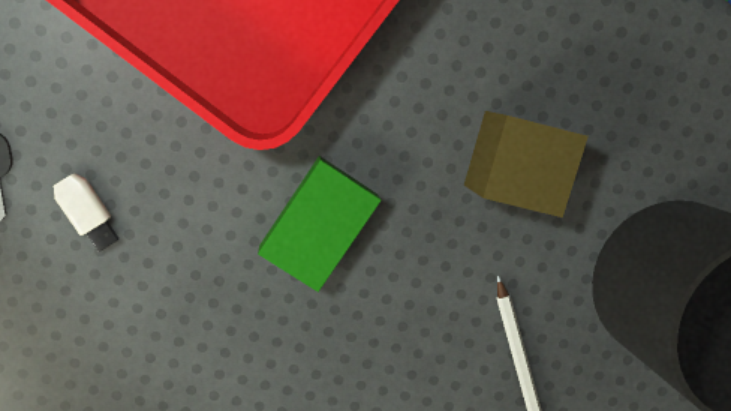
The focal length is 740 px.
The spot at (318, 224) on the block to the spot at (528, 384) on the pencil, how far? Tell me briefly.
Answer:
That's roughly 15.2 cm.
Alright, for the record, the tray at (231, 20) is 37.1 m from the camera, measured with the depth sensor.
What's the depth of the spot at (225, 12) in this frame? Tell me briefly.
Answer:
Depth: 37 cm.
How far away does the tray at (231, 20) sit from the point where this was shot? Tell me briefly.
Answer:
That 37.1 m doesn't fit this picture. I'd estimate 37.1 cm.
